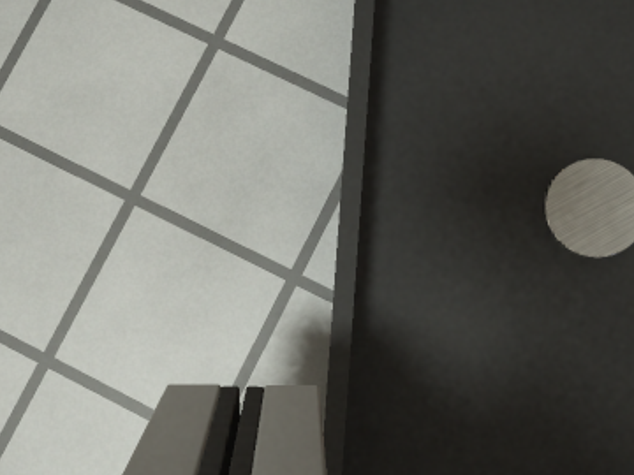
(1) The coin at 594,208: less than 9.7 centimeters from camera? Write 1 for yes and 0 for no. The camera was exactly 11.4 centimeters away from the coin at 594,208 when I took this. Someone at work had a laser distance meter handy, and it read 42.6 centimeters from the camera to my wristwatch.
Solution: 0
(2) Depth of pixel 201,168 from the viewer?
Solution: 12.3 centimeters
